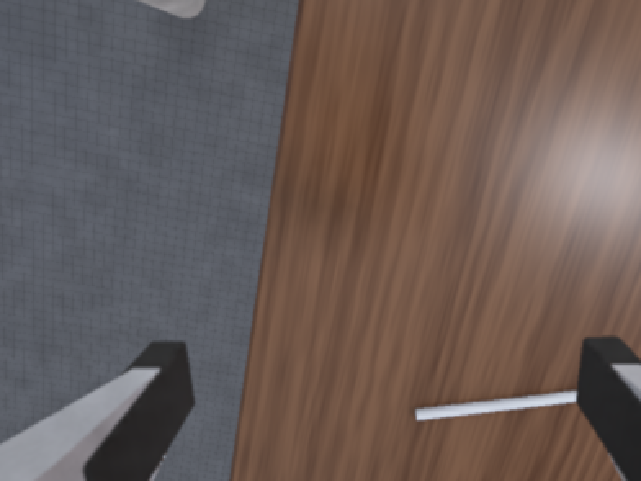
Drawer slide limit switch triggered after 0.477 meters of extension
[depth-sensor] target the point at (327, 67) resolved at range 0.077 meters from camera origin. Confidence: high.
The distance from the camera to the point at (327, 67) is 0.077 meters.
